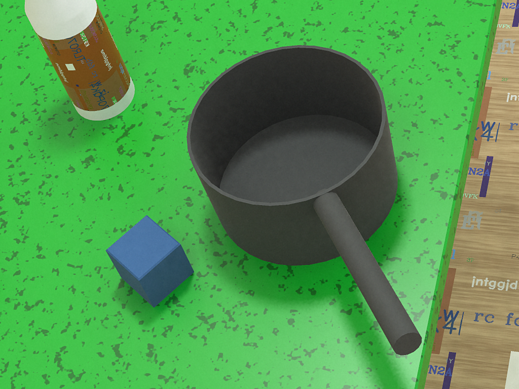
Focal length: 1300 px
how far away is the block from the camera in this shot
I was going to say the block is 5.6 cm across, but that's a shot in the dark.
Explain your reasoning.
Actual size ≈ 6.4 cm
Edge pixels: (126, 233), (175, 288)
Size in pixels = √((175 − 126)² + (288 − 233)²) = 74 px
Distance = focal length × actual size ÷ size in pixels = 1300 × 6.4 ÷ 74 = 112.4 cm
